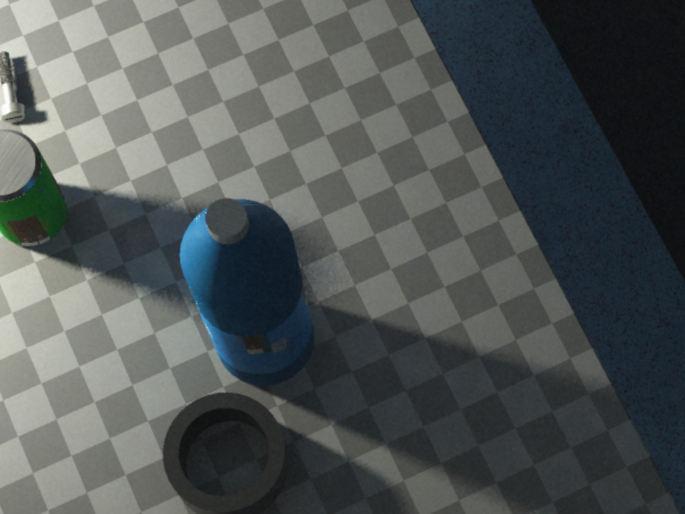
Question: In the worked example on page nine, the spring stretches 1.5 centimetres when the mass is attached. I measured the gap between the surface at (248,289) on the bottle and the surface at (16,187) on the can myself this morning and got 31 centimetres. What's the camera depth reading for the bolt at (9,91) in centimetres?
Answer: The depth is 183 centimetres.

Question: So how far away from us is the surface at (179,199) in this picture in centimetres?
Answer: The depth is 180 centimetres.

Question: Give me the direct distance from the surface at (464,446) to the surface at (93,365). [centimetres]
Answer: Straight line: 37 centimetres.

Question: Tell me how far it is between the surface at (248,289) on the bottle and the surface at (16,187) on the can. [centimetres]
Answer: I get 31 centimetres.

